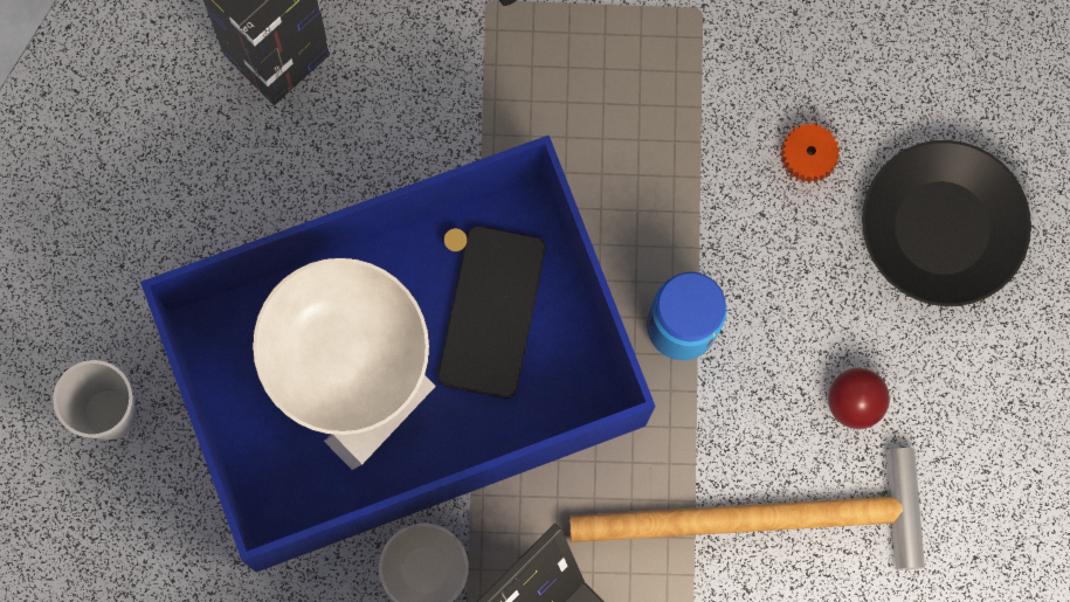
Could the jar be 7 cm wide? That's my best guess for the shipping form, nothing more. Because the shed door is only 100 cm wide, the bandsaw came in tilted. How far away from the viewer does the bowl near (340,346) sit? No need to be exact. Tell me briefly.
I'd estimate 195 cm.
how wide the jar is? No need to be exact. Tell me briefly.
I'd estimate 6 cm.
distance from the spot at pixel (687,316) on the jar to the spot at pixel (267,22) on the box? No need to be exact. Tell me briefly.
Close to 44 cm.
